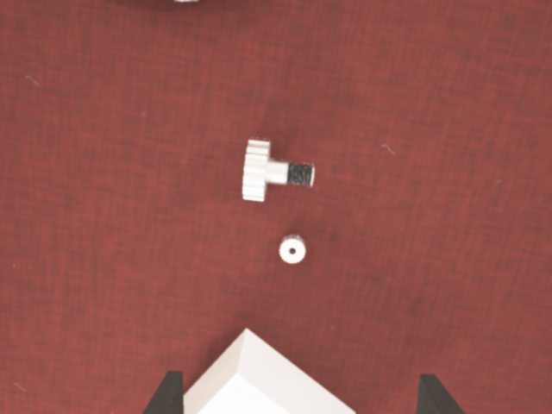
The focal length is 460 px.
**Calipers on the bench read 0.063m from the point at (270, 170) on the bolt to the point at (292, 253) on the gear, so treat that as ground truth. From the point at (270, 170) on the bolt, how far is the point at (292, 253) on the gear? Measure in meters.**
0.063m

